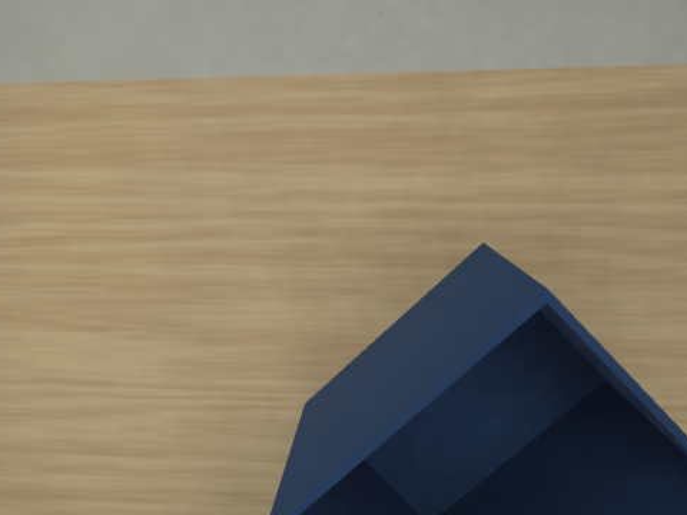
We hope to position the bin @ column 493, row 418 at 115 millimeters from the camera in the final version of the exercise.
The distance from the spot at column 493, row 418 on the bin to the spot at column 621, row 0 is 166 millimeters.
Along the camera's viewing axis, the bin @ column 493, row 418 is 232 millimeters out.
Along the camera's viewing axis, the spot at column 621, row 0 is 208 millimeters out.
